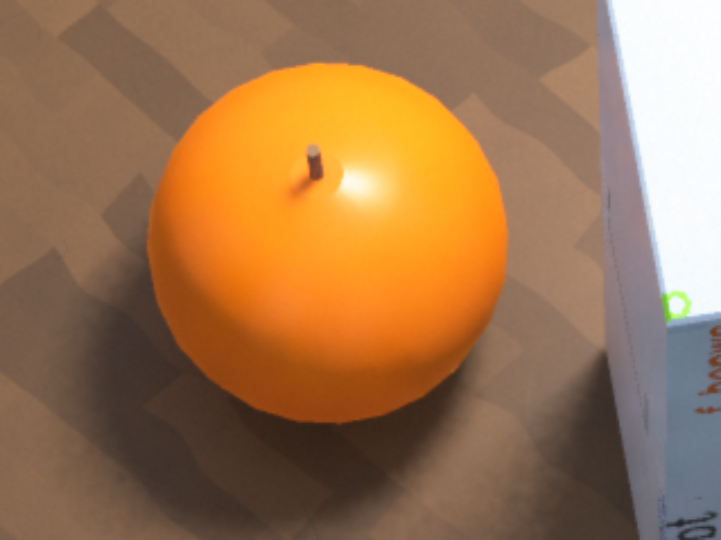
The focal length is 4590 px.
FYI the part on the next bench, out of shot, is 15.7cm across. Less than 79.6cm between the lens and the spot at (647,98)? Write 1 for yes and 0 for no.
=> 1
